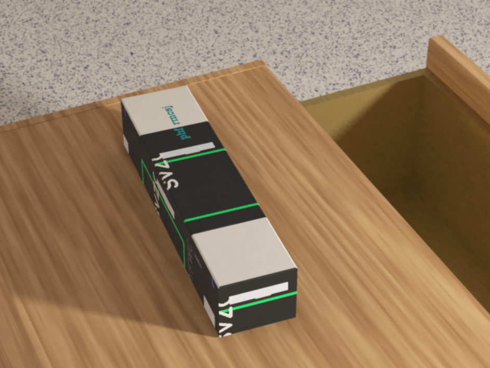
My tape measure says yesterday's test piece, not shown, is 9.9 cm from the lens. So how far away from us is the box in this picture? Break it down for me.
Physical span ~ 5.7 cm
Opposite edges: (166, 229), (248, 188)
Apparent span = sqrt((248 - 166)**2 + (229 - 188)**2) = 92 px
Focal length ~ 1200 px
Distance = focal length * physical span / apparent span = 1200 * 5.7 / 92 = 74.3 cm
